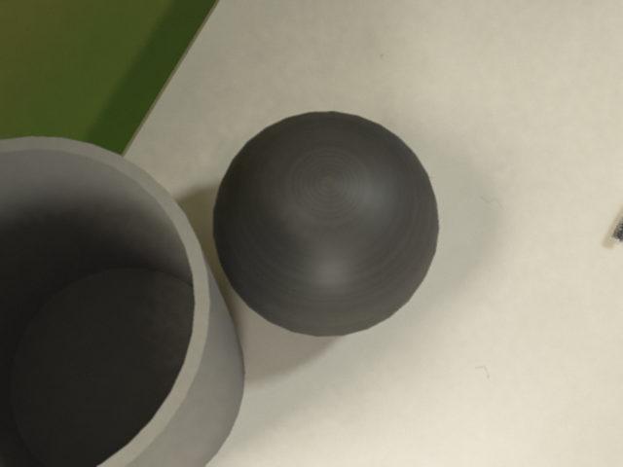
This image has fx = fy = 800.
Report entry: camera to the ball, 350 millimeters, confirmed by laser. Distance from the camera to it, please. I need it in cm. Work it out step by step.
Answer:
Depth = 35.0 cm (as stated)
No estimate is needed, so the answer is 35.0 cm.
